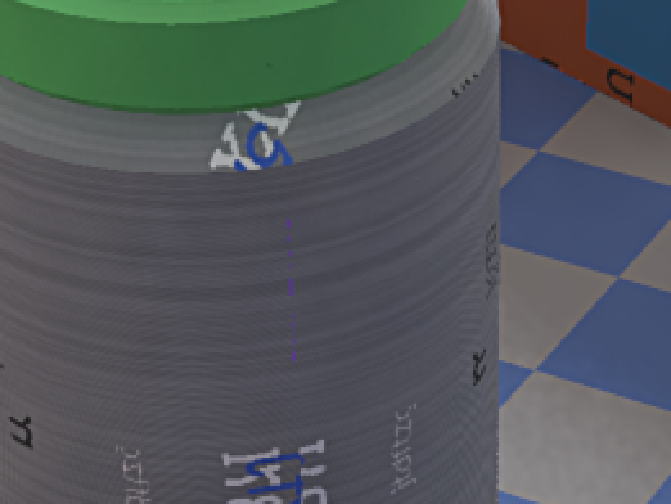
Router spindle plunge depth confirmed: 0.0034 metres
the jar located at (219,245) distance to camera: 0.34 metres
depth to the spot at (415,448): 0.37 metres
